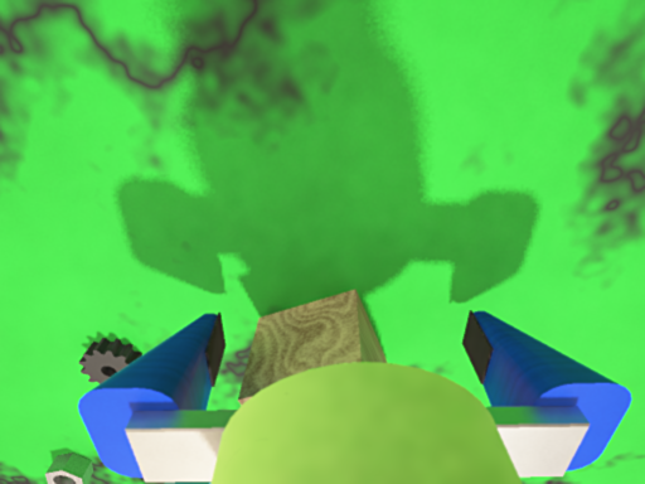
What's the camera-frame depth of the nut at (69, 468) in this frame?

0.208 m

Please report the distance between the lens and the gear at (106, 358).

0.165 m

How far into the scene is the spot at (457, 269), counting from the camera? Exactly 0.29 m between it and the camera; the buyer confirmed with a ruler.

0.29 m

